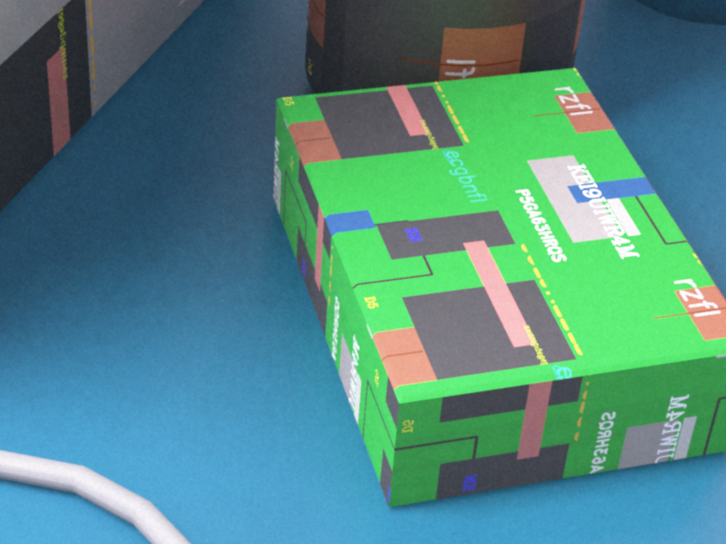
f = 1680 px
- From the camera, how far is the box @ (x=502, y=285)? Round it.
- 30 centimeters
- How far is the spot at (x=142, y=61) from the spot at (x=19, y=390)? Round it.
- 11 centimeters
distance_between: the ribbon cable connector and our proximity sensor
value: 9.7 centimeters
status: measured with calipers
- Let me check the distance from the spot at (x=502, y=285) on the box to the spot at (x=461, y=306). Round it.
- 1 centimeter
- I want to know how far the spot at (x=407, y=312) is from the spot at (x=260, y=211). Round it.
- 7 centimeters
